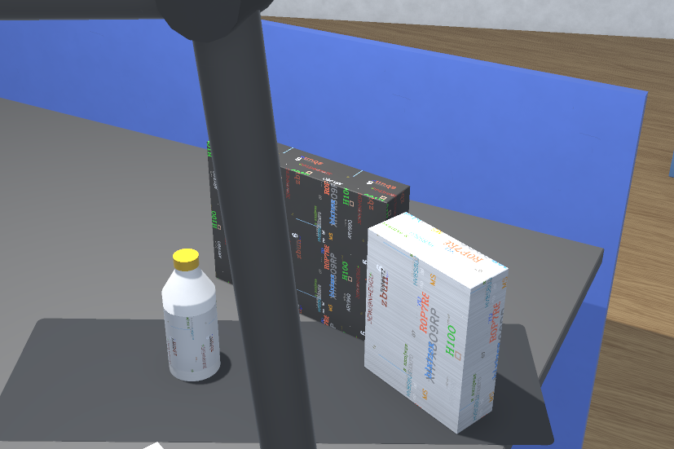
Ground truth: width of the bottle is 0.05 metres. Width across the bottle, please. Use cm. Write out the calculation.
Real span = 5.0 cm (as stated)
Answer: 5.0 cm
